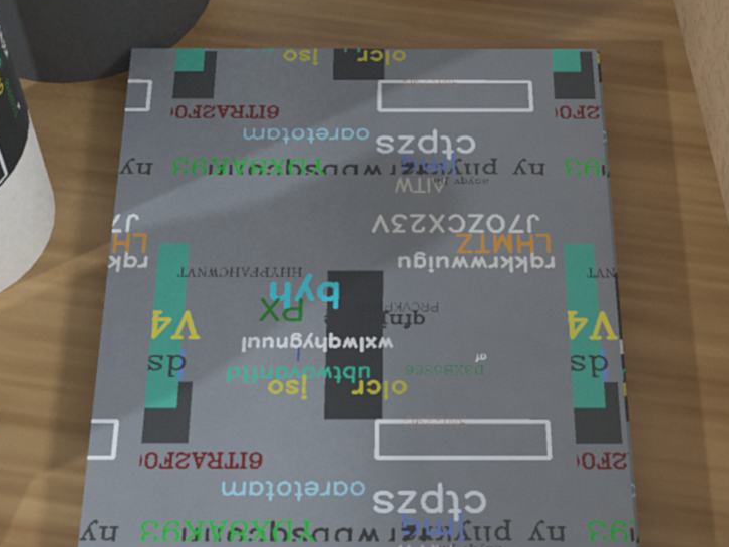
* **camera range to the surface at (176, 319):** 0.445 metres.
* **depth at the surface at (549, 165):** 0.47 metres.
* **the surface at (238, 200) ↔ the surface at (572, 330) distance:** 0.099 metres.
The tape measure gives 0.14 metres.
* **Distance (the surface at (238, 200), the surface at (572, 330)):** 0.14 metres.
